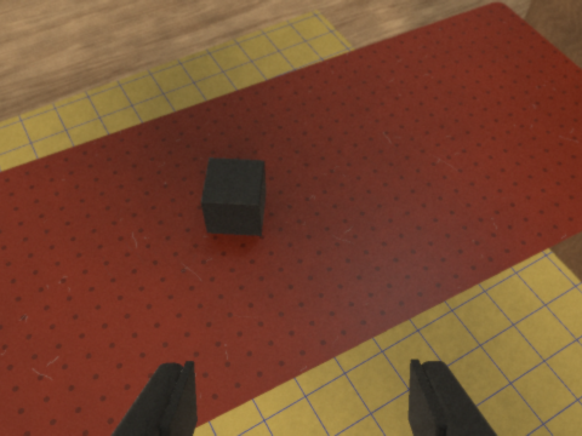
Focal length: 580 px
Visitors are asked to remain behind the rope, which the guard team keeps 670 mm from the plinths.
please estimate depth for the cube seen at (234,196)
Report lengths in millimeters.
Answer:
371 mm.
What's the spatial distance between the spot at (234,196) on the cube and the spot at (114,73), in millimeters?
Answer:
1127 mm.
